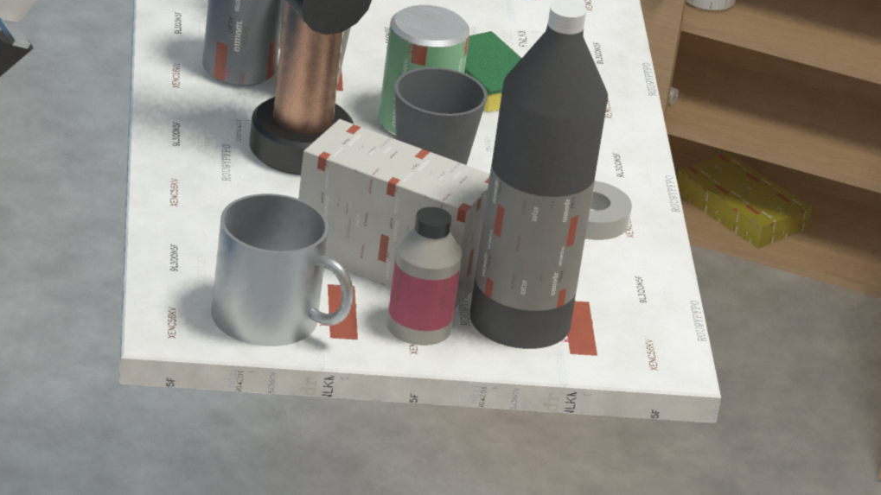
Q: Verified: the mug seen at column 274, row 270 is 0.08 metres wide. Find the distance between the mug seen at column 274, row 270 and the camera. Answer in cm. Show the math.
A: Physical size ≈ 8.0 cm (from the question)
Opposite edges: (216, 264), (350, 277)
Size in the image = √((350 − 216)² + (277 − 264)²) = 135 px
Focal length ≈ 3590 px
Depth = focal length × physical size / size in the image = 3590 × 8.0 / 135 = 212.7 cm
